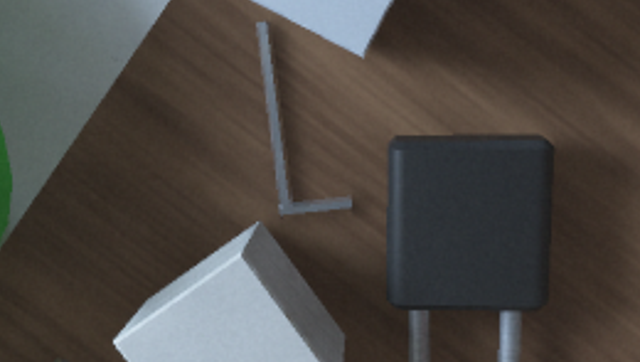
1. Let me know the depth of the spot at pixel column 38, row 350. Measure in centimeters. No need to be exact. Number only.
23
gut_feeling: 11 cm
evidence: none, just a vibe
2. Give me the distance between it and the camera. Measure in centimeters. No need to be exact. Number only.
23
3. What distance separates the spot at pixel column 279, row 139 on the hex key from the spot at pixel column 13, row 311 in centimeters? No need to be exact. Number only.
7
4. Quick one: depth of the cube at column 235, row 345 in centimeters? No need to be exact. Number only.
19
